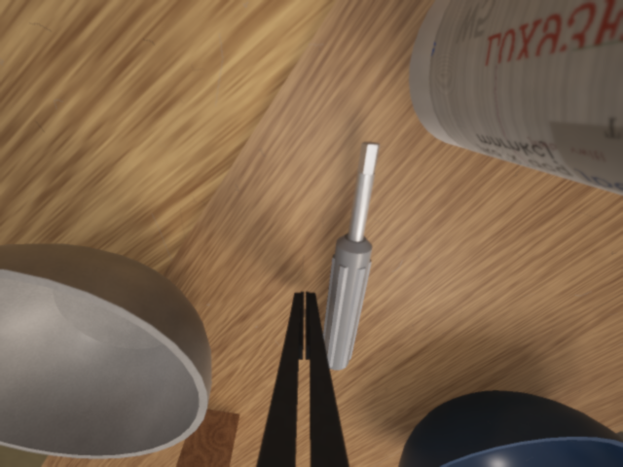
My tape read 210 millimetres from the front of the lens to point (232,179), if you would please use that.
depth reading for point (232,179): 210 millimetres
